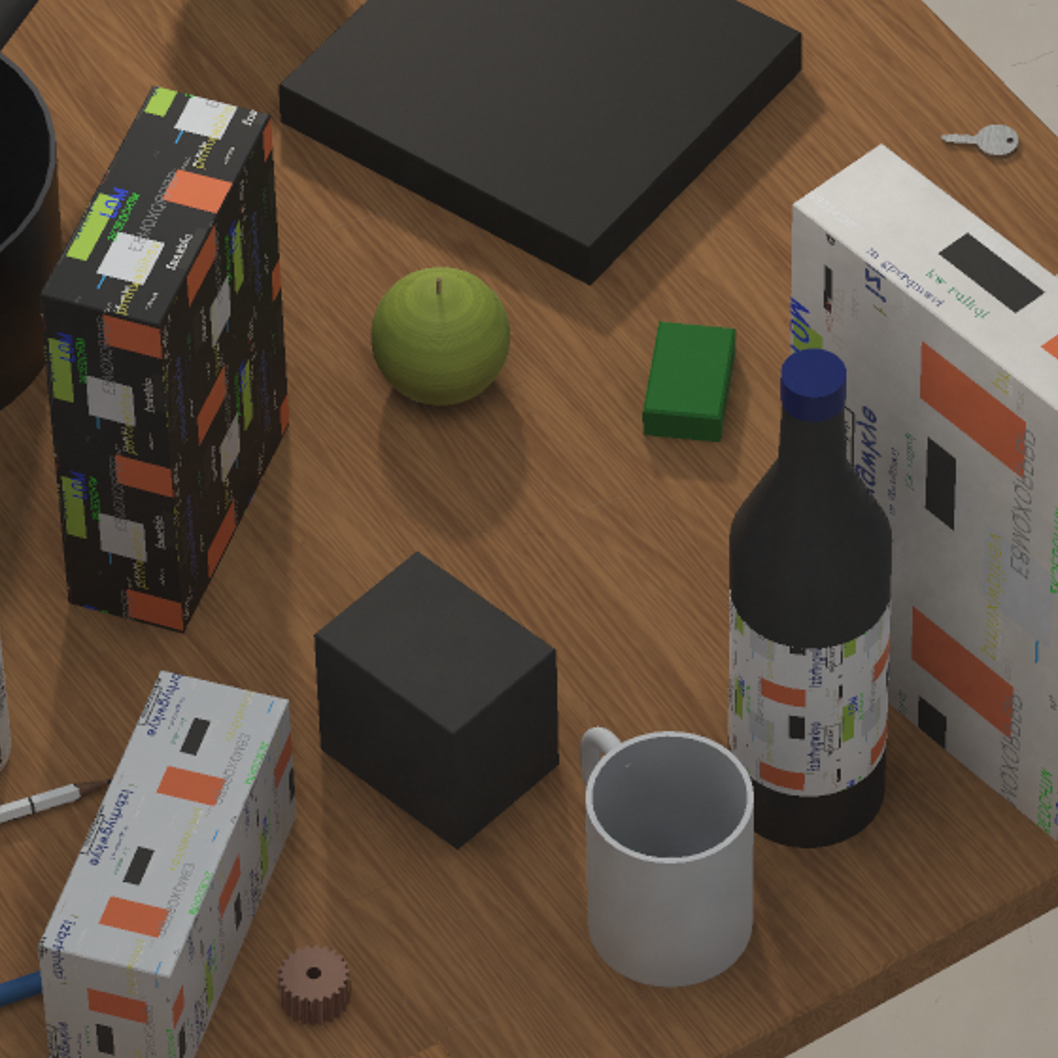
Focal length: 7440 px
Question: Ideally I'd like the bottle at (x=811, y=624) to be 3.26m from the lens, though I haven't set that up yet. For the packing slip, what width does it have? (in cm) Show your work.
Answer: Distance from the camera ≈ 347.6 cm
Edges: (730, 597), (890, 597)
Size in the image = 890 − 730 = 160 px
True size = distance from the camera × size in the image / focal length = 347.6 × 160 / 7440 = 7.5 cm
